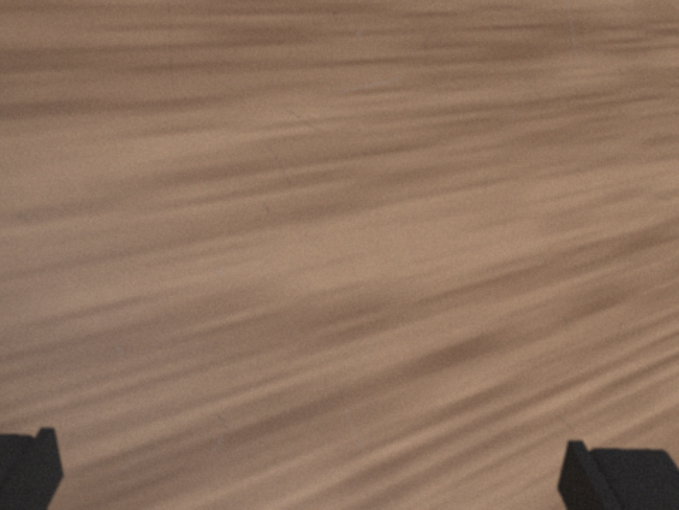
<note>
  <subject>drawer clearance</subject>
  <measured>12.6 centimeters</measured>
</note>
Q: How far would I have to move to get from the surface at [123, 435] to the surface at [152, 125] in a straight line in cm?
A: 6.4 cm.
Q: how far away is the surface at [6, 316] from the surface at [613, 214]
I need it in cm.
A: 16.9 cm.
